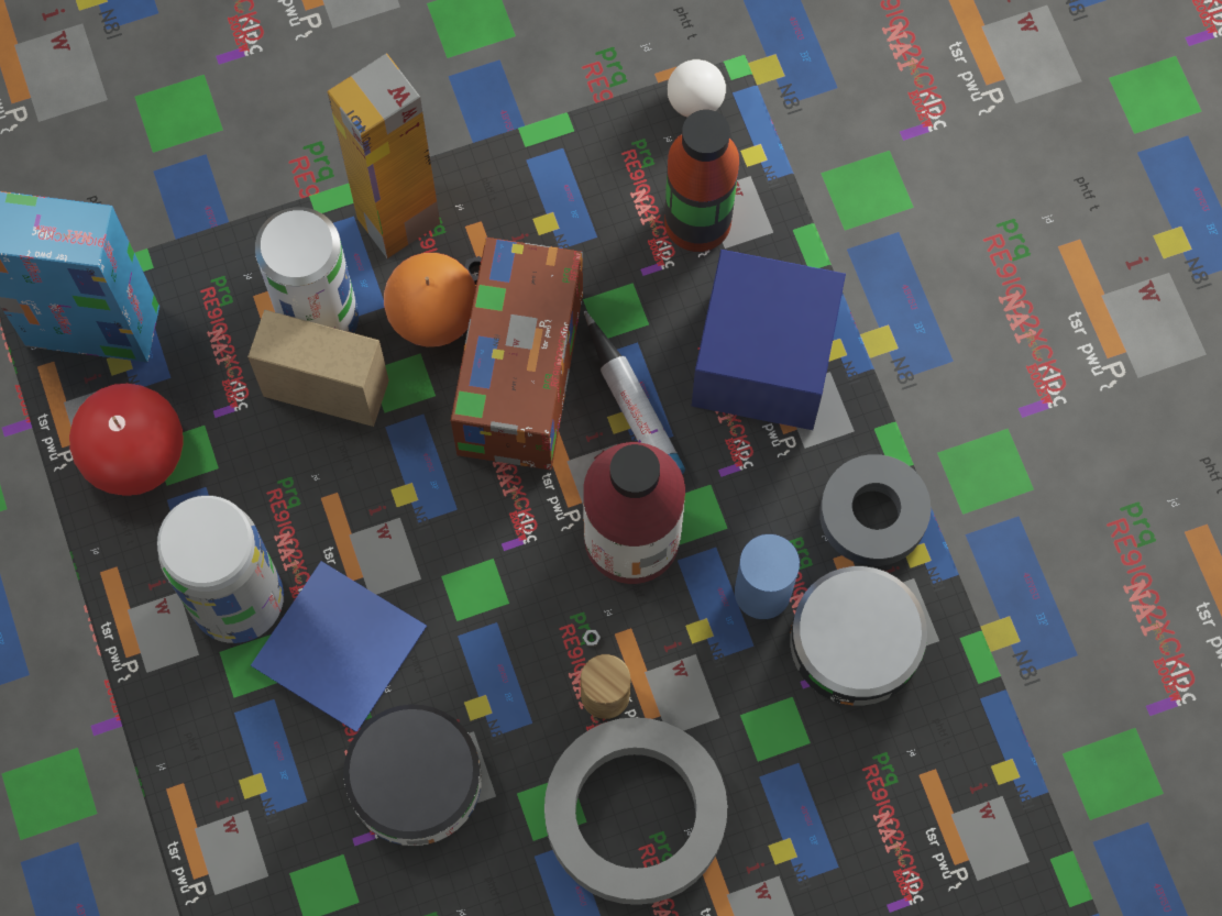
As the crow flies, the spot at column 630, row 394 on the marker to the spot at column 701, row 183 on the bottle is 0.5 feet.
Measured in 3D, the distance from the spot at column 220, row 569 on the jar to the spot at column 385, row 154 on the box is 0.9 feet.
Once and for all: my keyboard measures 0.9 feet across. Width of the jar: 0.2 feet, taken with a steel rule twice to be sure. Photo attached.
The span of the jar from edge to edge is 0.2 feet.
